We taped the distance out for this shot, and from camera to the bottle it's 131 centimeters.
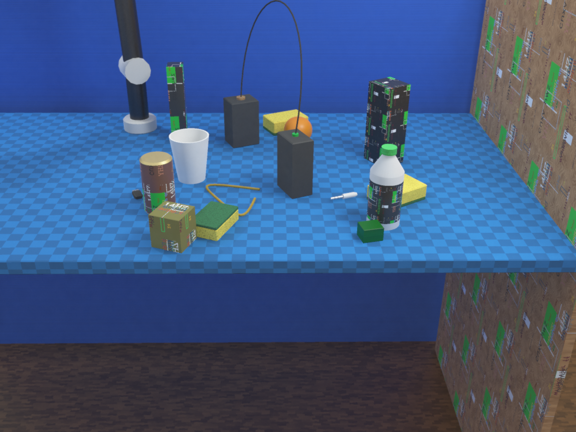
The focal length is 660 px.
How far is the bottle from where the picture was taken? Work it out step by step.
Depth = 131.0 cm, as given
No estimate is needed, so the answer is 131.0 cm.
